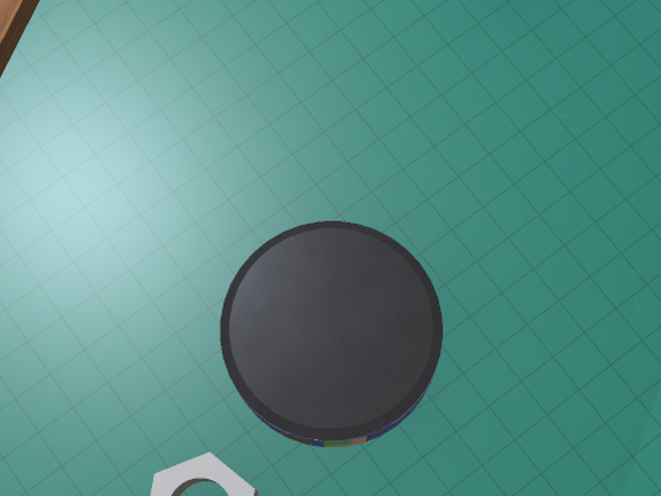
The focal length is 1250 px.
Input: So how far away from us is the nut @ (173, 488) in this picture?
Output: 47.2 cm
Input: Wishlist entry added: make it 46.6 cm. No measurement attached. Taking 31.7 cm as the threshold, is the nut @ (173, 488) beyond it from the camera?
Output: yes
